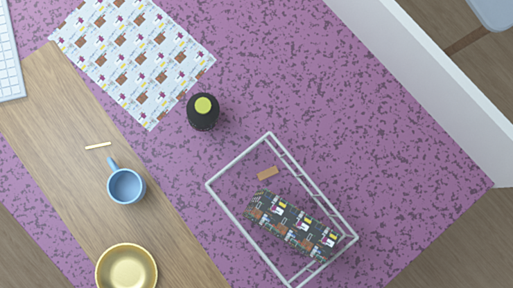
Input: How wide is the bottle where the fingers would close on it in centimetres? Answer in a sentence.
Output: My estimate is 6.3 cm.
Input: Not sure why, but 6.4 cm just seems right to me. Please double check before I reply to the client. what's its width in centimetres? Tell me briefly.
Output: Close to 6.3 cm.
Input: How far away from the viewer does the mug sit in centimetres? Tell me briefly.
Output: 137.2 cm or so.
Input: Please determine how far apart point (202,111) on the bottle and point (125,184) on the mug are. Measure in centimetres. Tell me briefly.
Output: Estimated: 25.6 cm.
